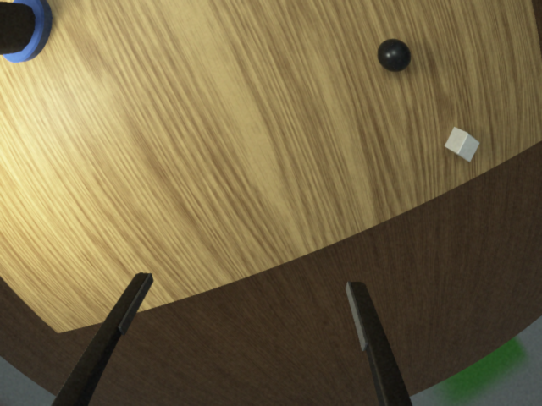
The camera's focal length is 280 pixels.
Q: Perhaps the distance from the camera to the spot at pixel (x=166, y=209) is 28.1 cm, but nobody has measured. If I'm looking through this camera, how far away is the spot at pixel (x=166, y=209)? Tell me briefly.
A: Depth: 35.1 cm.
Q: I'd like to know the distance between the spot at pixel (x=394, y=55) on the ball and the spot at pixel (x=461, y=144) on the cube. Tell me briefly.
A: Approximately 16.1 cm.
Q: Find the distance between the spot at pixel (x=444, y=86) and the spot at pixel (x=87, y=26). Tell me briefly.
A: My estimate is 45.2 cm.
